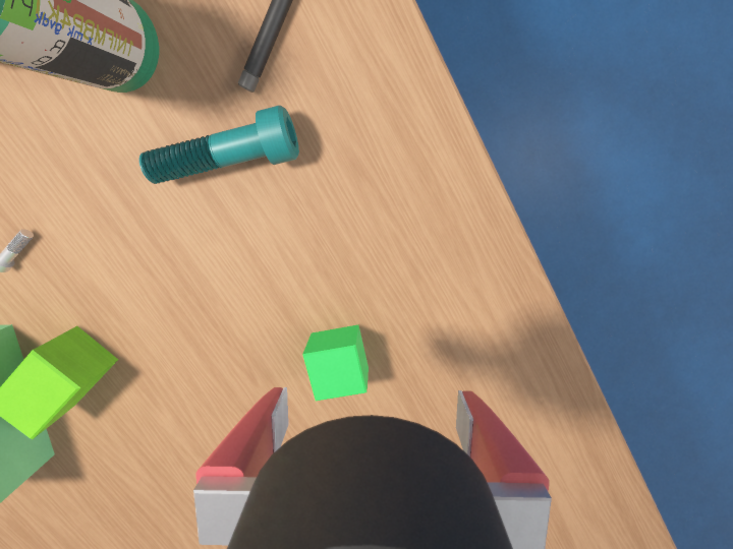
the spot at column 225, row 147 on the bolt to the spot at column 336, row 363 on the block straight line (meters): 0.144
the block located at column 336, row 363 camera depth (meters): 0.253
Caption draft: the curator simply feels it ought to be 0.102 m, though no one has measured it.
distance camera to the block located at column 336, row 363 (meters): 0.253
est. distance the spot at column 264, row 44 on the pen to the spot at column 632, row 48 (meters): 1.193
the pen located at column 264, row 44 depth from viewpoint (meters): 0.227
